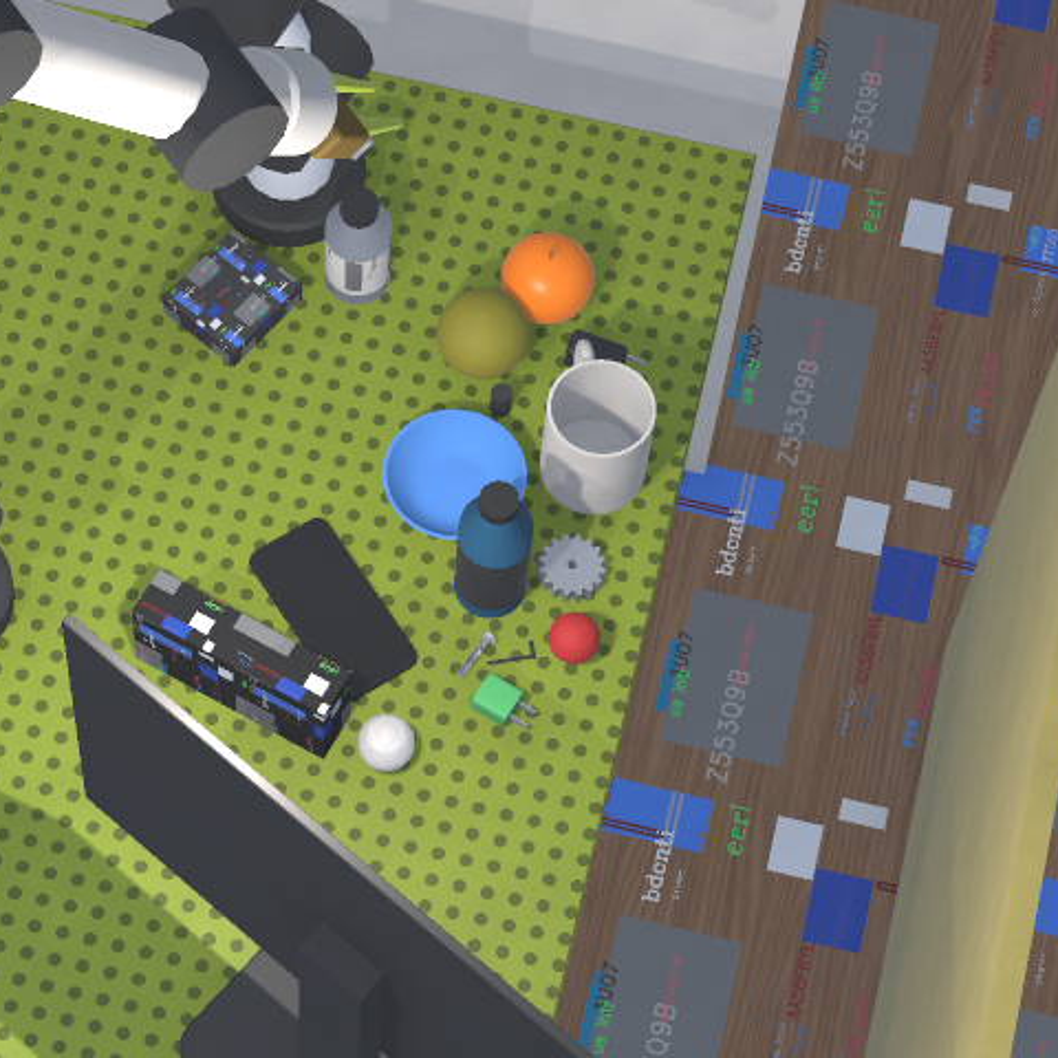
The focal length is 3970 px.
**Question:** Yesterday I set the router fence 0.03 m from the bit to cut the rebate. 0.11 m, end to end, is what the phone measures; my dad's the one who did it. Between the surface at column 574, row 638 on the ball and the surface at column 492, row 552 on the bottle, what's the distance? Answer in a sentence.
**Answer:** The 3D distance between the surface at column 574, row 638 on the ball and the surface at column 492, row 552 on the bottle comes to 0.08 m.

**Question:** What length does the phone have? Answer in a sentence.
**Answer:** Along its longest axis, the phone measures 0.11 m.

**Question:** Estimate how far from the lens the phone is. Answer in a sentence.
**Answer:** The z-distance from the camera to the phone is 2.36 m.

